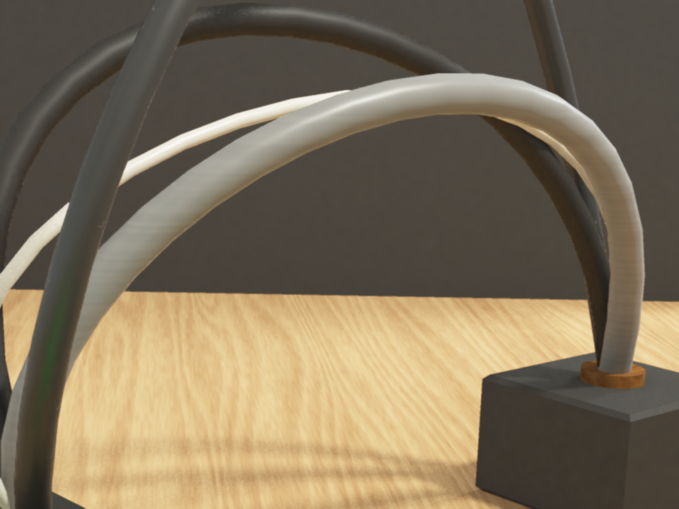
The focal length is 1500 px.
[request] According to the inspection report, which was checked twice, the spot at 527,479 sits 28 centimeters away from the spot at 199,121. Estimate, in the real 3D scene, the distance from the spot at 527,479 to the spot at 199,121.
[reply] 28 centimeters.
